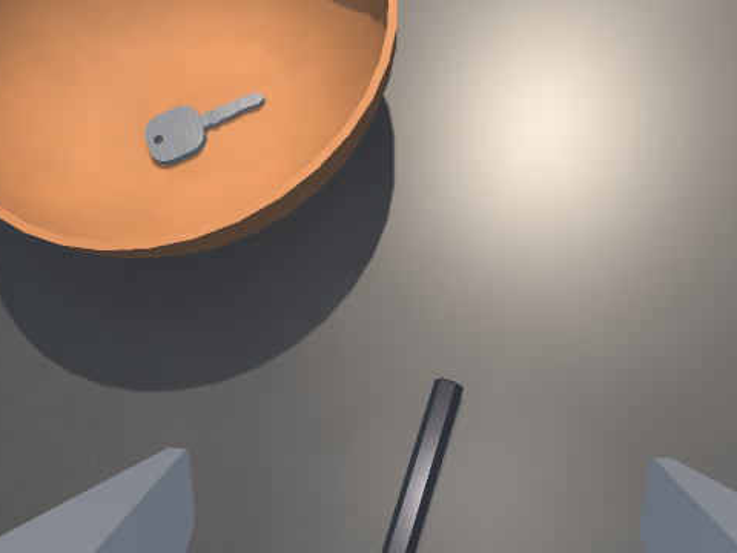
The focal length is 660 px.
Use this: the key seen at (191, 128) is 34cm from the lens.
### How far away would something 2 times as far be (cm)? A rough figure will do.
68cm

